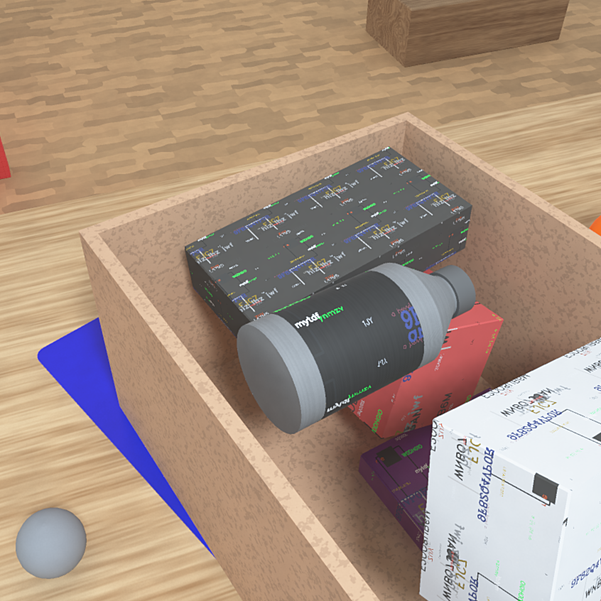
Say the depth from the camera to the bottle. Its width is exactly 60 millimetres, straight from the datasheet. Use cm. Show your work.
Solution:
Physical span ~ 6.0 cm (as stated)
Opposite edges: (335, 285), (385, 385)
Apparent span = sqrt((385 - 335)**2 + (385 - 285)**2) = 112 px
Focal length ~ 740 px
Distance from the camera = focal length * physical span / apparent span = 740 * 6.0 / 112 = 39.6 cm
